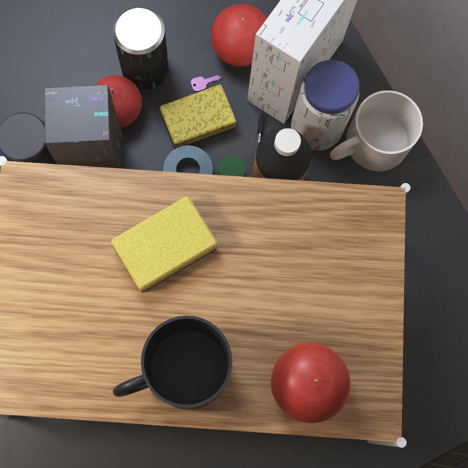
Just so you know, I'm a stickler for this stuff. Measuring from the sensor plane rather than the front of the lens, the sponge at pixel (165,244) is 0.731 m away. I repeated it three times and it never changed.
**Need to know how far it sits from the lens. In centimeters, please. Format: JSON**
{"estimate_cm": 73.1}

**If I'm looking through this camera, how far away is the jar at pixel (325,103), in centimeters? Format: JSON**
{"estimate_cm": 80.2}

